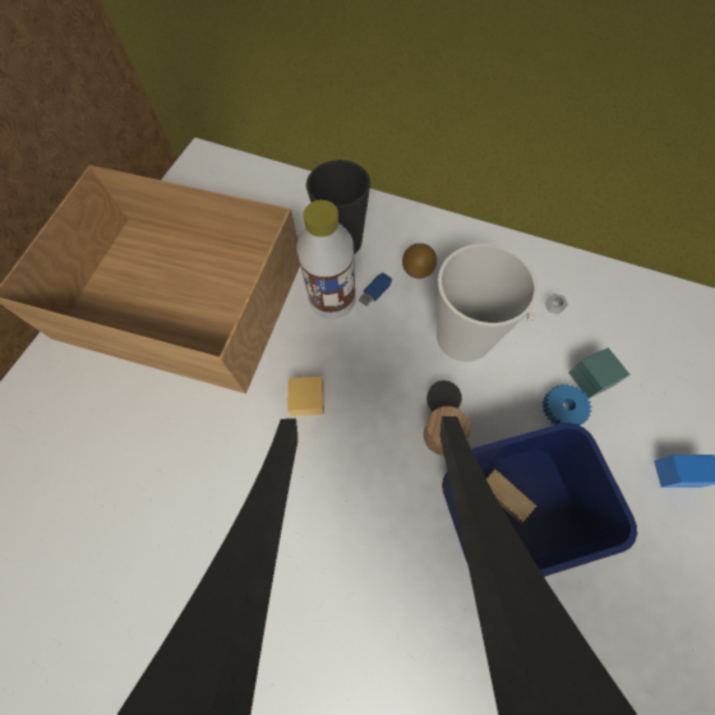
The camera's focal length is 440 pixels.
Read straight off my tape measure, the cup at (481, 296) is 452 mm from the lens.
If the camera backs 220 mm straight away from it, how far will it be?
That comes to 672 mm.
